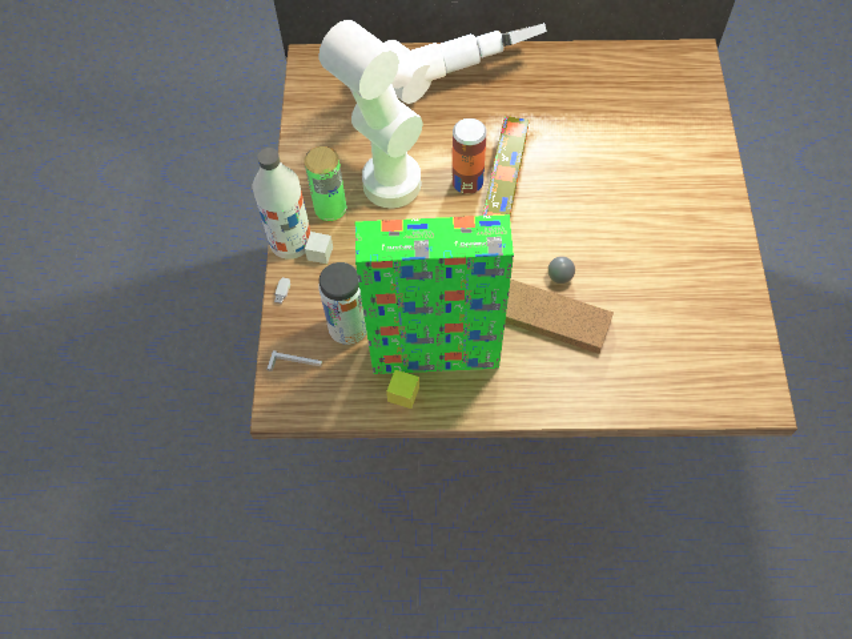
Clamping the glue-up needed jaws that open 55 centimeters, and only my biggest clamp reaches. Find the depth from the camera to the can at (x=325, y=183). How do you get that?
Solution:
Real size ≈ 5.2 cm
Edges: (309, 187), (341, 180)
Apparent size = √((341 - 309)² + (187 - 180)²) = 33 px
Focal length ≈ 900 px
Distance = focal length × real size / apparent size = 900 × 5.2 / 33 = 141.8 cm
